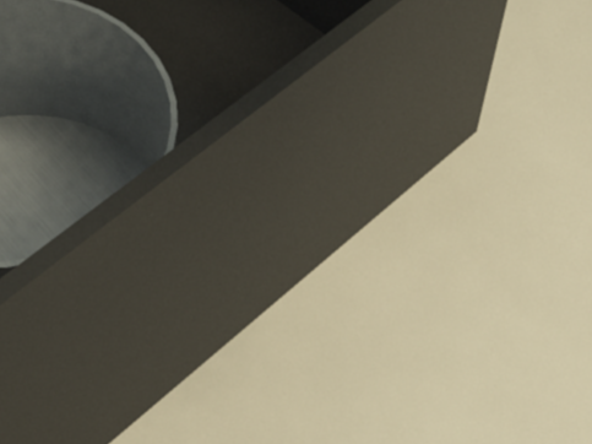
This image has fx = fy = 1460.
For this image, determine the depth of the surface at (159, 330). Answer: 66.6 centimeters
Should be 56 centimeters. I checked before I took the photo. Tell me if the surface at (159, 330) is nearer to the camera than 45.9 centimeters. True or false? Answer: False
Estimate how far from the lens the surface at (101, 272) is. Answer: 49.5 centimeters
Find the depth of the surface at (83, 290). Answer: 49.3 centimeters
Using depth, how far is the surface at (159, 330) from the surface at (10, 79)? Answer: 16.3 centimeters
